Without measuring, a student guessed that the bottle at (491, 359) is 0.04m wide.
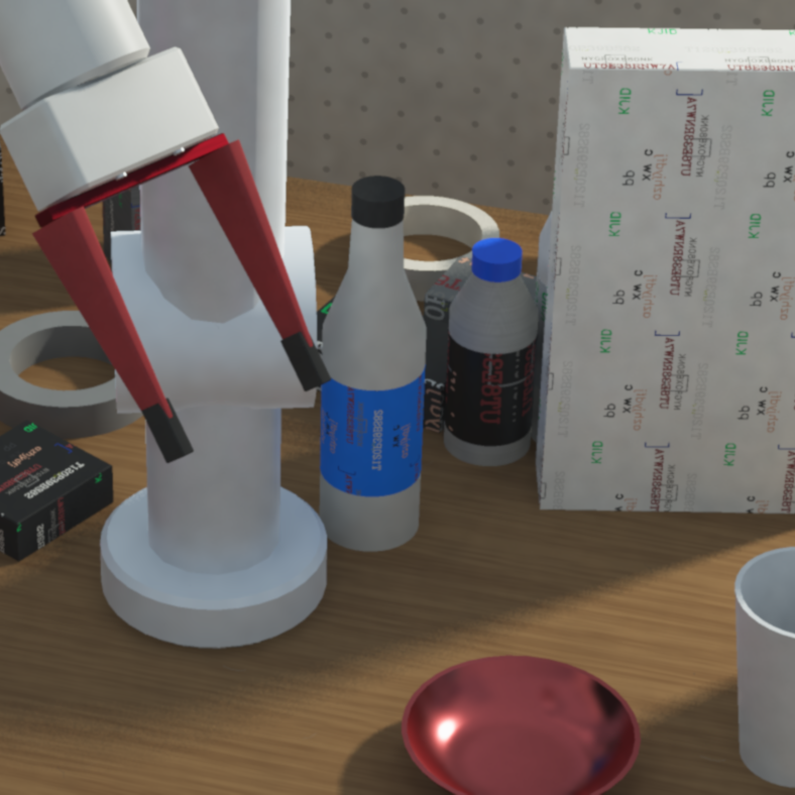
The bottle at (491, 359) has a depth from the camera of 1.84m.
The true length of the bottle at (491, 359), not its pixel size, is 0.15m.
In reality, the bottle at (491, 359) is 0.05m wide.
